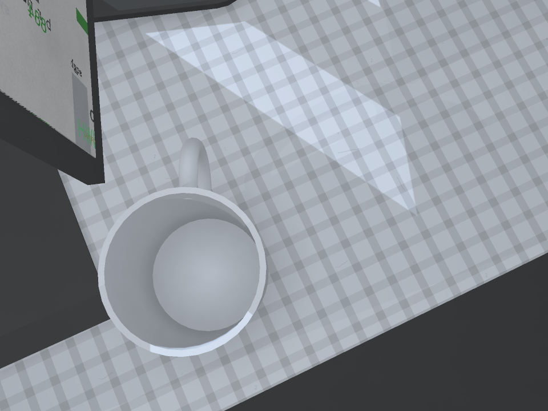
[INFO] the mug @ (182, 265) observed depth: 313 millimetres
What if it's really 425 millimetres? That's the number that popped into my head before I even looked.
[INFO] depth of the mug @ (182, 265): 313 millimetres
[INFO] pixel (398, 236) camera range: 320 millimetres
